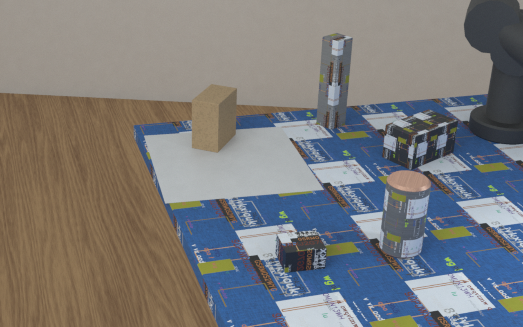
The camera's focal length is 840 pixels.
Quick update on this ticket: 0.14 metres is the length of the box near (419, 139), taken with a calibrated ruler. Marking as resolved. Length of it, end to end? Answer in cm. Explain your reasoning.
Actual span = 14.0 cm (your figure)
Answer: 14.0 cm
